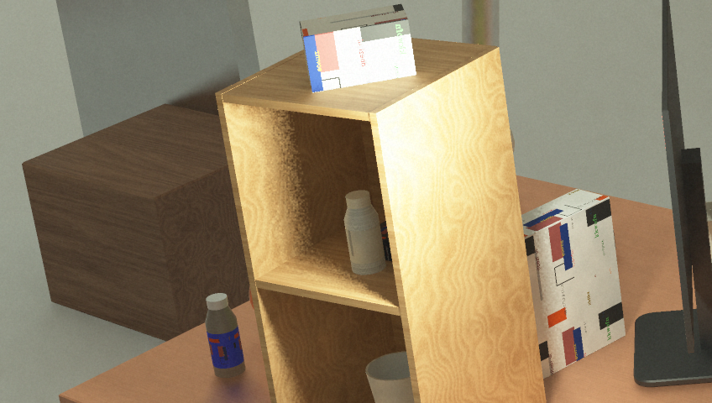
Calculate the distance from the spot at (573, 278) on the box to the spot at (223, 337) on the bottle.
0.51 meters

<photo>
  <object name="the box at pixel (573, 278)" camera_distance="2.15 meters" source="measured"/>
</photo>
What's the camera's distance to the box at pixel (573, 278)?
2.15 meters

